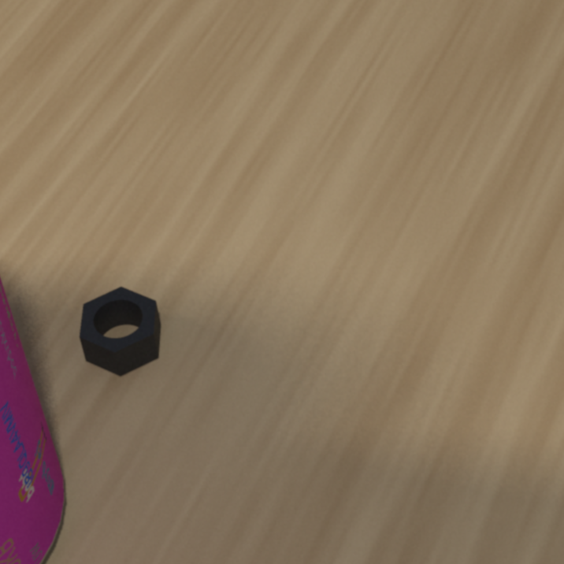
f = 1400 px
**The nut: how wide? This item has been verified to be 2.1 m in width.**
That 2.1 m doesn't fit this picture. I'd estimate 2.1 cm.

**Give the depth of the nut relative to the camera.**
36.8 cm

